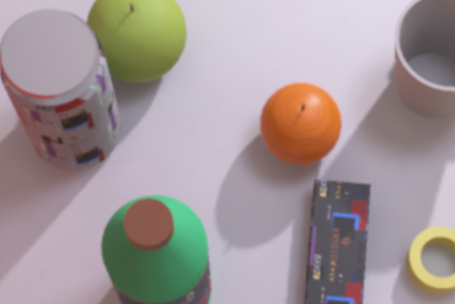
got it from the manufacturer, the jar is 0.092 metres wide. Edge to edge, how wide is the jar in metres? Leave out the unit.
0.092
